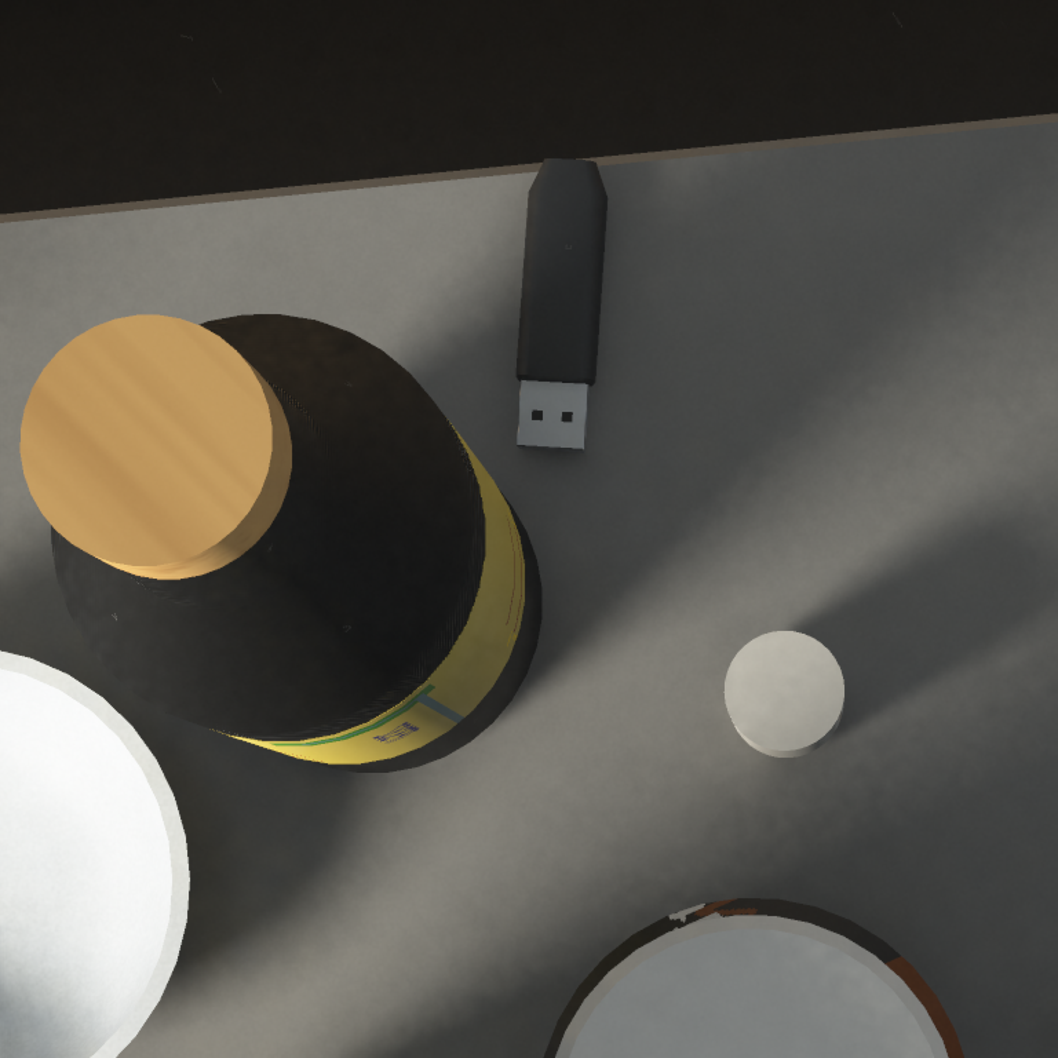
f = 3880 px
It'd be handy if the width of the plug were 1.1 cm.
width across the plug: 1.4 cm
